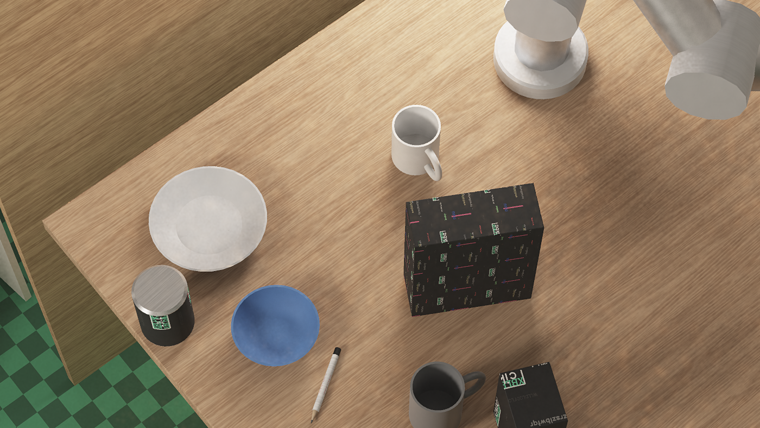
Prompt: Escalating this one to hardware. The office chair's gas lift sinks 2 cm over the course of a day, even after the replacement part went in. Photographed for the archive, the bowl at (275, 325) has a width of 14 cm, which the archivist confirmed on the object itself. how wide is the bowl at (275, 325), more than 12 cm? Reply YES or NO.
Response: YES

